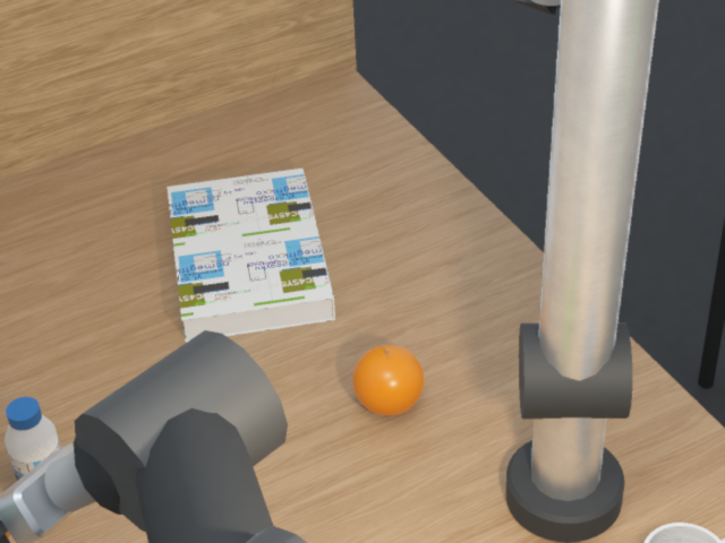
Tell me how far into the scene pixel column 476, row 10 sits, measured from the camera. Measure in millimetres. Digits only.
3550
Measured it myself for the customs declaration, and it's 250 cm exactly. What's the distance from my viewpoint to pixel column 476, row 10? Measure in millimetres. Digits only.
2500
